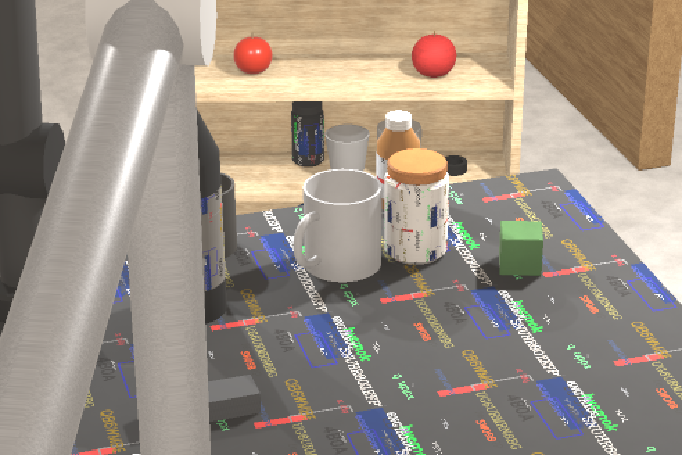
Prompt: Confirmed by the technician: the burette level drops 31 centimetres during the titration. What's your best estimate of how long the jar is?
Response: The true length of the jar, not its pixel size, is 13 centimetres.

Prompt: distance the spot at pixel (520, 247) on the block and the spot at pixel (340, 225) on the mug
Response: The segment joining the spot at pixel (520, 247) on the block and the spot at pixel (340, 225) on the mug has a length of 20 centimetres.

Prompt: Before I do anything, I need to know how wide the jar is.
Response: The true width of the jar is 7 centimetres.

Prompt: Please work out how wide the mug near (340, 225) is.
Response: Measured across, the mug near (340, 225) comes to 9 centimetres.

